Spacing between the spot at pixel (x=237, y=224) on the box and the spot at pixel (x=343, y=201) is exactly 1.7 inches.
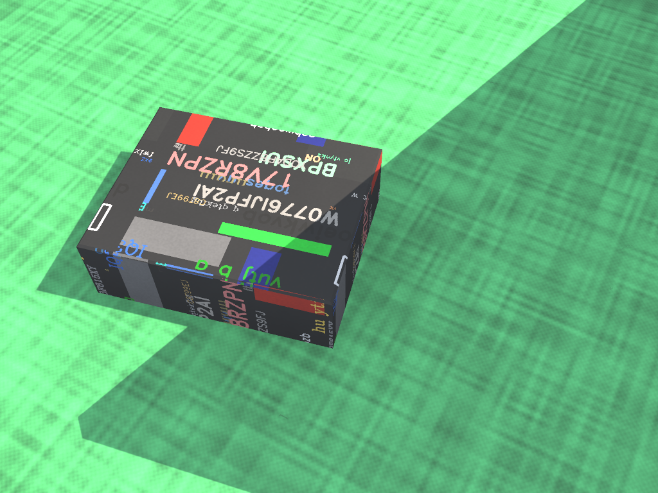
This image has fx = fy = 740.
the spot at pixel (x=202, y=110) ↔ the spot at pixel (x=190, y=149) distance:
2.8 inches
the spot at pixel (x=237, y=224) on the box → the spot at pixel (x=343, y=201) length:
1.7 inches
